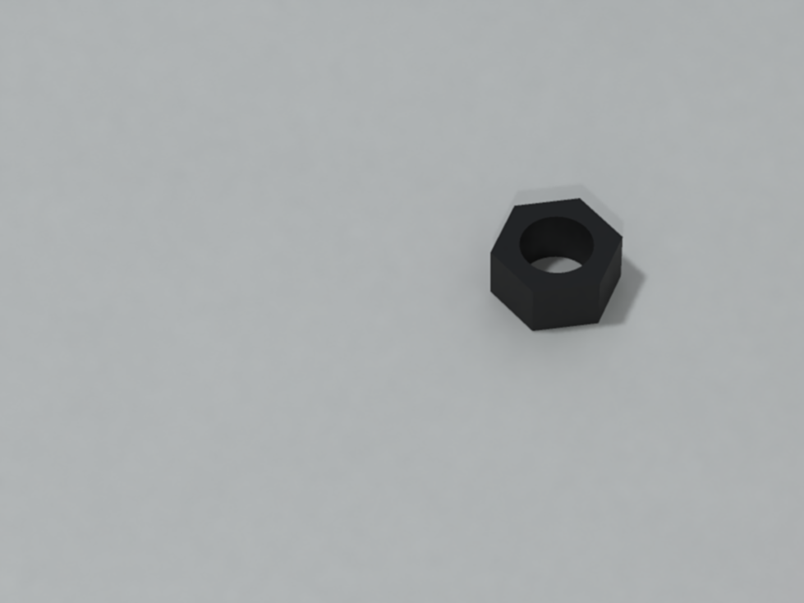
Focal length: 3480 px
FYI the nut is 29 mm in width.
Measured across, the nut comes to 29 mm.
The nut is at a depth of 780 mm.
